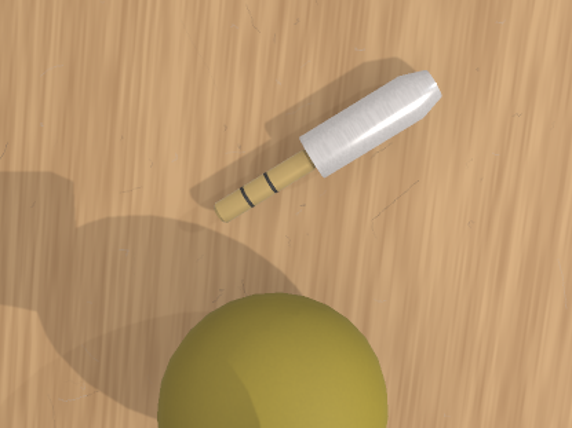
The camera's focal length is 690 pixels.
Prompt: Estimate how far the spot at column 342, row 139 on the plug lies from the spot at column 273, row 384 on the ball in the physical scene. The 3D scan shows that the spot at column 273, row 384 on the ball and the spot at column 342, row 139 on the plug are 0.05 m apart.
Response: 0.05 m.

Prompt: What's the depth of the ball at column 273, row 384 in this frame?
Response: 0.111 m.

